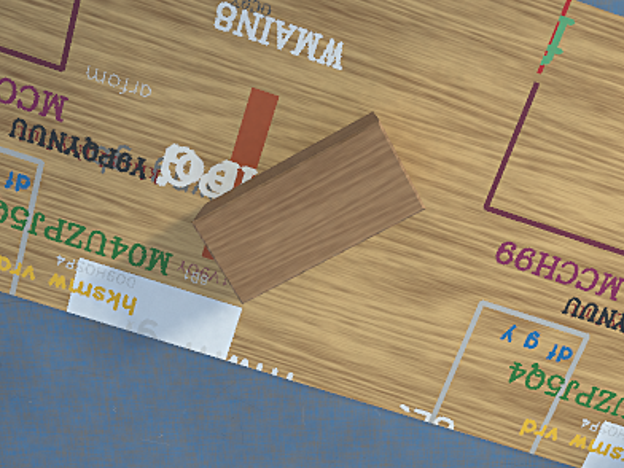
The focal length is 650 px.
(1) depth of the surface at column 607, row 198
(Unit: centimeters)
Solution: It's about 36.1 cm away.
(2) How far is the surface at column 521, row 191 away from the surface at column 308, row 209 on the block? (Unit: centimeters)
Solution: Estimated: 12.5 cm.
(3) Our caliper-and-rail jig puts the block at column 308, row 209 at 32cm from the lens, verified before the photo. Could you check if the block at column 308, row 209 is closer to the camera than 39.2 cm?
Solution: Yes
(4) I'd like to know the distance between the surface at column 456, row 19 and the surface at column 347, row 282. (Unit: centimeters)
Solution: Straight line: 15.5 cm.
